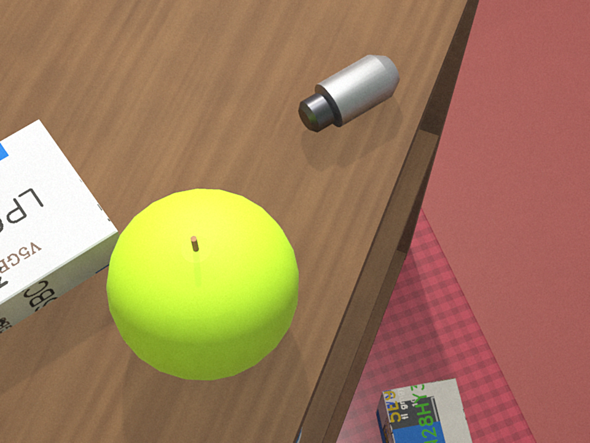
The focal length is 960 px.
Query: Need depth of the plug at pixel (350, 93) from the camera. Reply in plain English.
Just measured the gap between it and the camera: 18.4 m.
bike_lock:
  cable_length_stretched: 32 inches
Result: 18.4 m can't be right. It looks like about 18.4 inches.
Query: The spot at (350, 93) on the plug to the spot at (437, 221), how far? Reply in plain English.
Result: They're about 50.5 inches apart.
